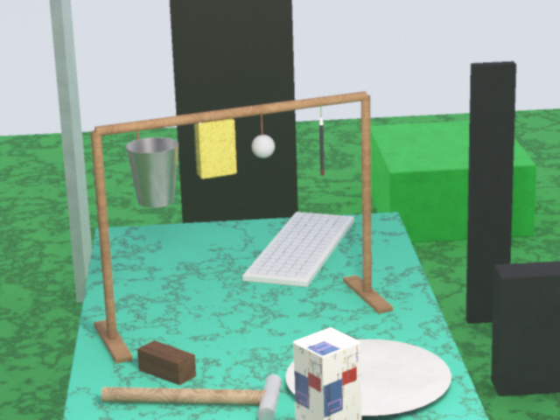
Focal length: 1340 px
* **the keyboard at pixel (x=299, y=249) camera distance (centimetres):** 269
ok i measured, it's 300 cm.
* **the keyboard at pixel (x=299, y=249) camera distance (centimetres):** 300
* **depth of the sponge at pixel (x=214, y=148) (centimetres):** 256
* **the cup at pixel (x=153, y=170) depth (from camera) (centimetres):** 244
